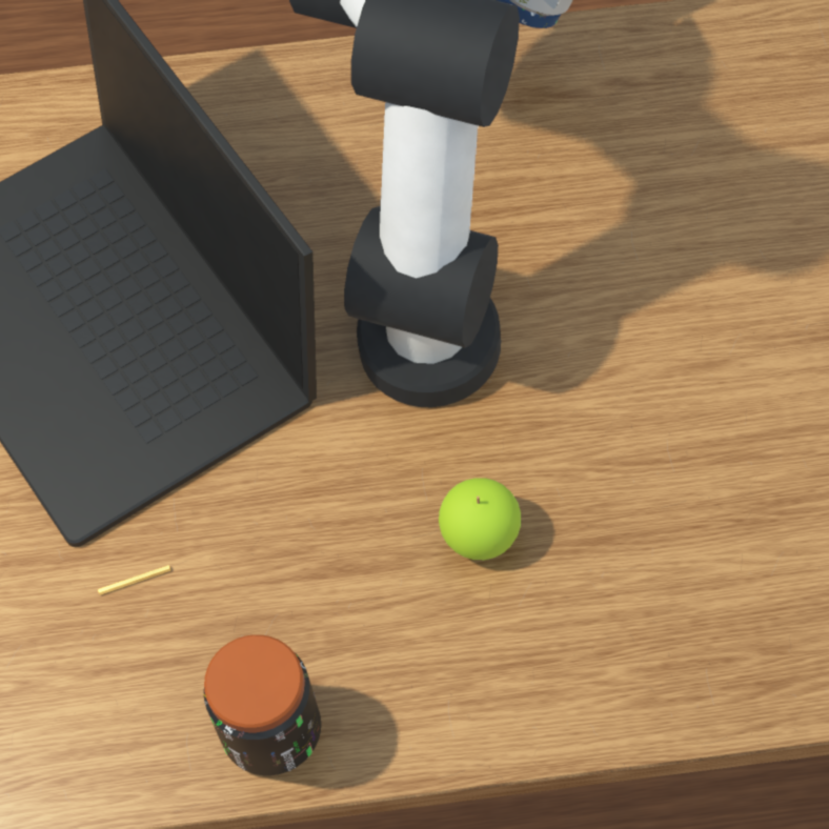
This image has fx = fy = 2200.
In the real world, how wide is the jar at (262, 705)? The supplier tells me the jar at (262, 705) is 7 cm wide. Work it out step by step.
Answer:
Actual size ≈ 7.0 cm (from the question)
Answer: 7.0 cm
